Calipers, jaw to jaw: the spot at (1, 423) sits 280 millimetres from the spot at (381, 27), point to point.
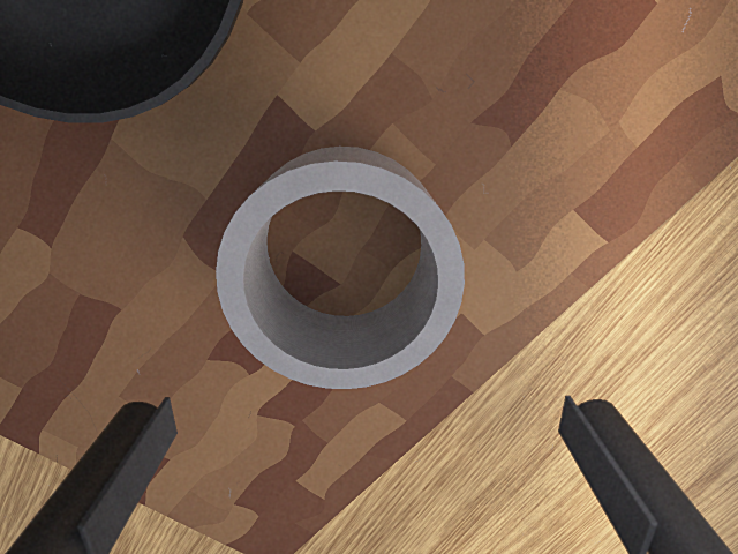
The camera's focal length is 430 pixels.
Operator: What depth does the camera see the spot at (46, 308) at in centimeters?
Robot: About 21 centimetres.
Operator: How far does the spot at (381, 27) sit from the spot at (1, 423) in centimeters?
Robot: 28 centimetres.
